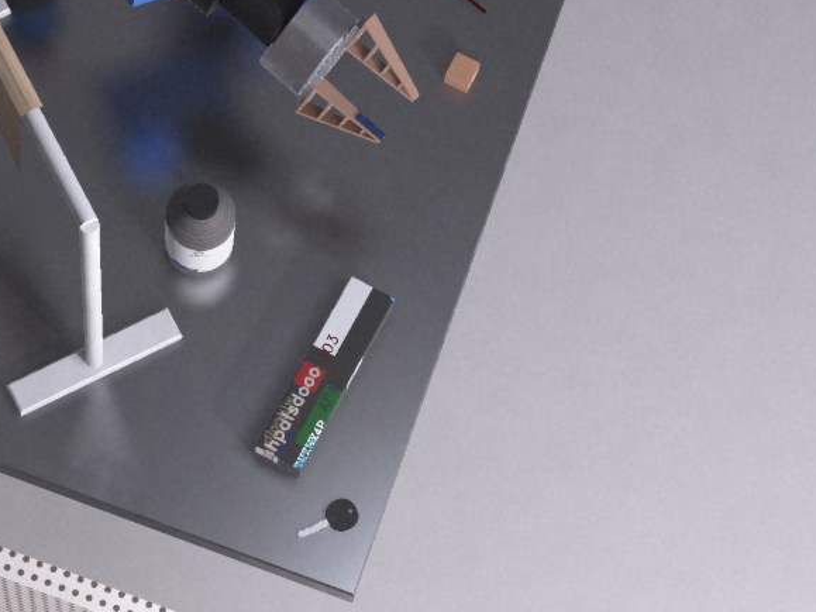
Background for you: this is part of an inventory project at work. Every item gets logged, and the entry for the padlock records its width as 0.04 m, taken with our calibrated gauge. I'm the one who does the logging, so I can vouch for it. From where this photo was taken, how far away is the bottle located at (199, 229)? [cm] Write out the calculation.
Real size ≈ 5.9 cm
Edges: (165, 228), (233, 228)
Apparent size = 233 - 165 = 68 px
Focal length ≈ 2990 px
Distance from the camera = focal length · real size / apparent size = 2990 · 5.9 / 68 = 259.4 cm
